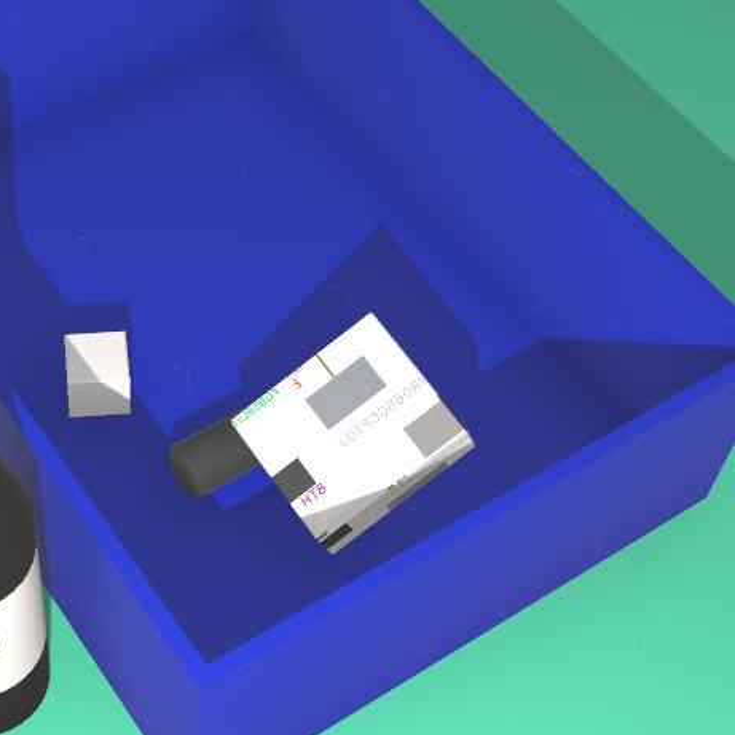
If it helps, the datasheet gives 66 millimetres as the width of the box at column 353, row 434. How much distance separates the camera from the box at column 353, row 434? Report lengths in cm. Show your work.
Physical size = 6.6 cm (your figure)
Endpoints: (281, 488), (423, 378)
Size in pixels = √((423 − 281)² + (488 − 378)²) = 180 px
Focal length ≈ 1650 px
Distance = focal length × physical size / size in pixels = 1650 × 6.6 / 180 = 60.5 cm
